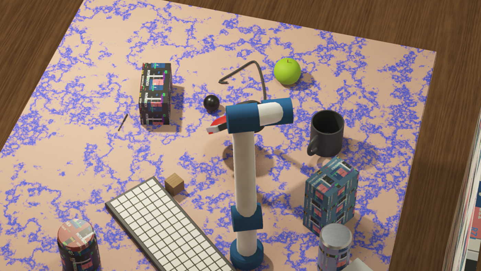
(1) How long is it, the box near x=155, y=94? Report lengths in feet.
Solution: 0.5 feet
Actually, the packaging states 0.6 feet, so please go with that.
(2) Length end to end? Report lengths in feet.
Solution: 0.6 feet
